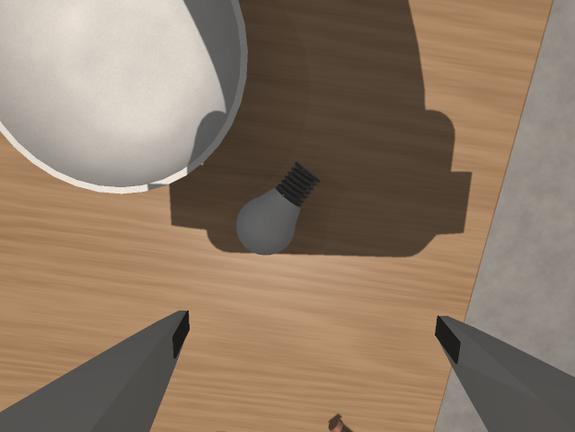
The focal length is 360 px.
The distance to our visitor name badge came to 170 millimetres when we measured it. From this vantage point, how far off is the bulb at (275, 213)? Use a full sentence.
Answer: The camera is separated from the bulb at (275, 213) by 176 millimetres.
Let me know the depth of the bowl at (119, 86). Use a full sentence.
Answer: Along the camera's viewing axis, the bowl at (119, 86) is 185 millimetres out.
